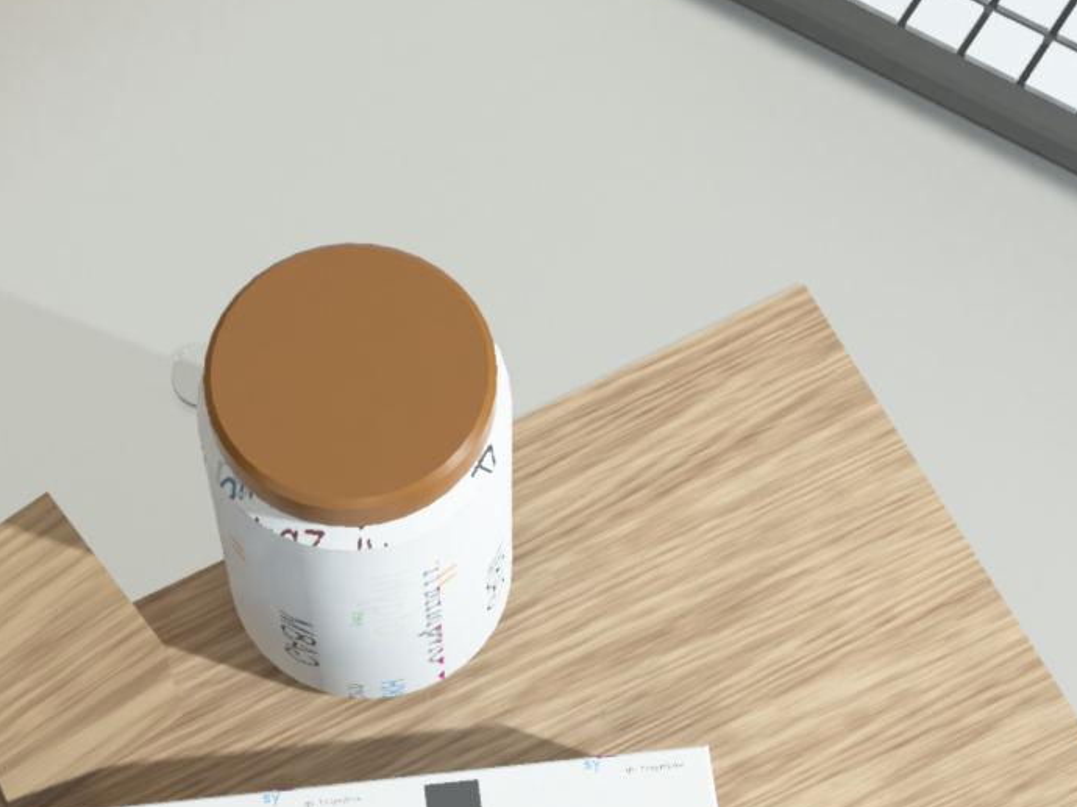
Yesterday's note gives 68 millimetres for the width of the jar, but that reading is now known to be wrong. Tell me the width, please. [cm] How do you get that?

Depth ≈ 83.9 cm
Opposite edges: (208, 474), (510, 466)
Apparent span = sqrt((510 - 208)^2 + (474 - 466)^2) = 302 px
Focal length ≈ 3420 px
Real span = depth * apparent span / focal length = 83.9 * 302 / 3420 = 7.4 cm
